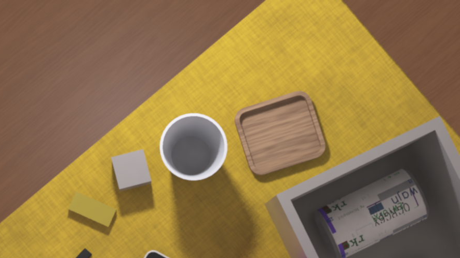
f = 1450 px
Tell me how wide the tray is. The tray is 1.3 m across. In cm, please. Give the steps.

1.3 m can't be right, so I'll go by the picture.
Distance from the camera: about 175.3 cm
Edge pixels: (242, 145), (317, 121)
Apparent size = sqrt((317 - 242)^2 + (145 - 121)^2) = 79 px
Real size = distance from the camera * apparent size / focal length = 175.3 * 79 / 1450 = 9.6 cm
